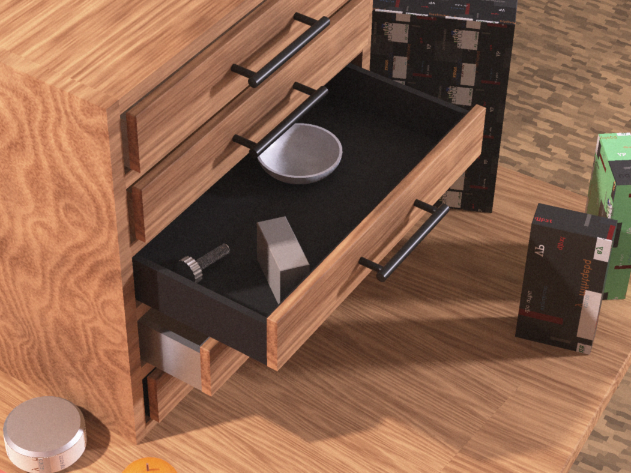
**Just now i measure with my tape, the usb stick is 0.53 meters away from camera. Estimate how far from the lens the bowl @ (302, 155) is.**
1.74 meters

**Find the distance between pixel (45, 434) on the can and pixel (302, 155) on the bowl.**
0.41 meters

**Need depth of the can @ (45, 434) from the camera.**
1.64 meters

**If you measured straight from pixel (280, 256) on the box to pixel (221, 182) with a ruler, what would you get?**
0.19 meters

